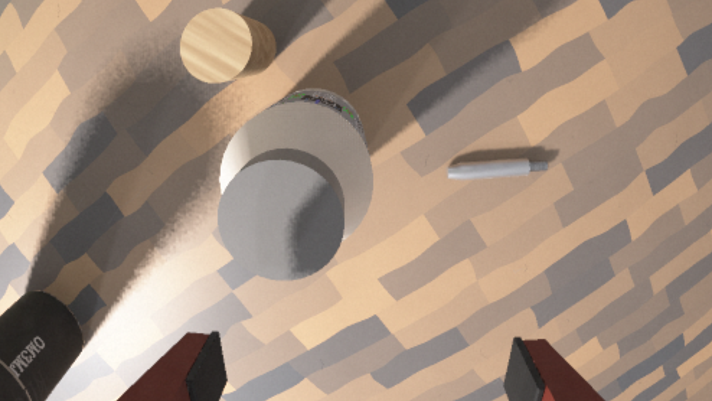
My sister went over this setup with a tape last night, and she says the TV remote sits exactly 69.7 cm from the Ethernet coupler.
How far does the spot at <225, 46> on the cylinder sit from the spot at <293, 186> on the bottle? That's roughly 7.2 cm.
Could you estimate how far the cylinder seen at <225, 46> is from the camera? Looks like 14.3 cm.
